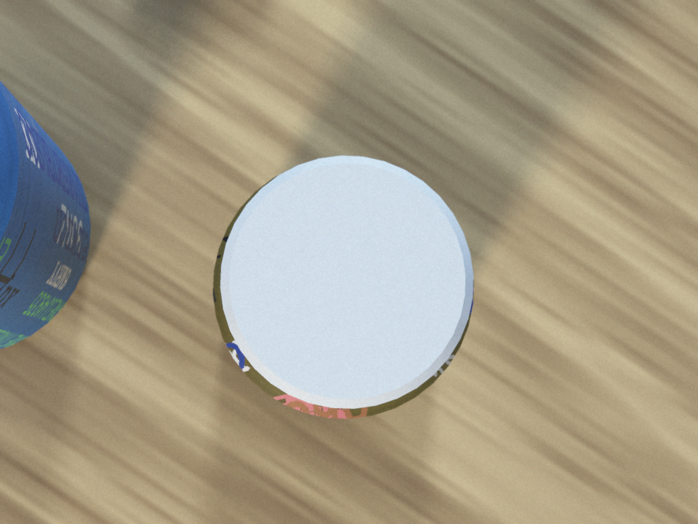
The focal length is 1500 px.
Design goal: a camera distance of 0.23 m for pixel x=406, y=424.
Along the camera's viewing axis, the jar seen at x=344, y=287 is 0.327 m out.
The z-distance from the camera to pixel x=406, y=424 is 0.427 m.
